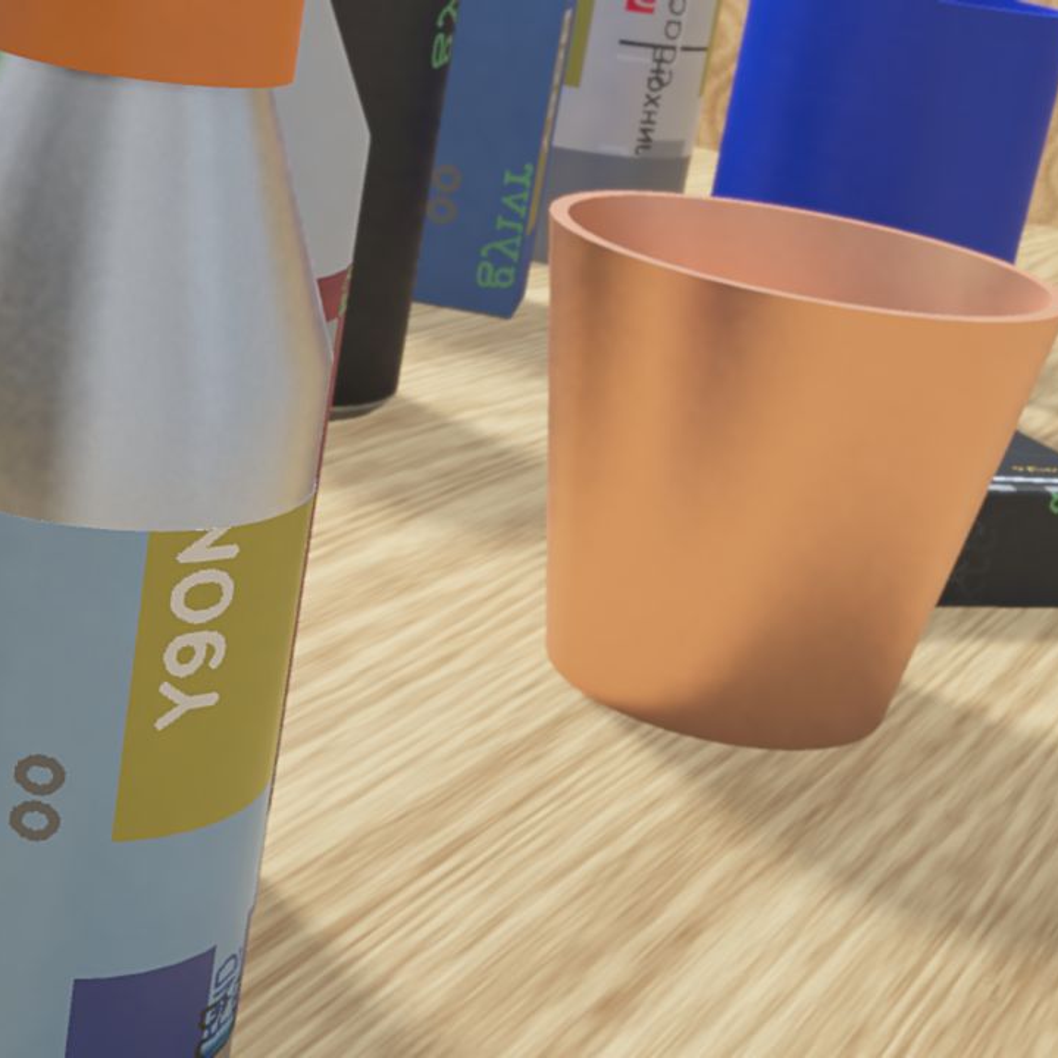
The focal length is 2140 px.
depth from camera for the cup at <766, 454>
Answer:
~337 mm
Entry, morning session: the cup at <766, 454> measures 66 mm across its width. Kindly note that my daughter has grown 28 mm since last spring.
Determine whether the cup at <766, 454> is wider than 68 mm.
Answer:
no
